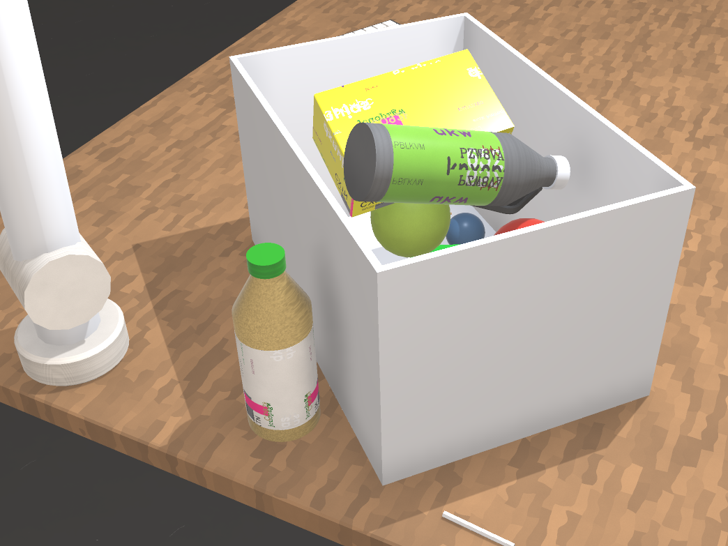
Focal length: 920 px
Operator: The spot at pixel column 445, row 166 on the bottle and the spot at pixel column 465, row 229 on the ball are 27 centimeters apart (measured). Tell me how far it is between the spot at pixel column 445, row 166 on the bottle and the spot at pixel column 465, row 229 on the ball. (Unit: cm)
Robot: 27 centimeters, going by the figure you gave.
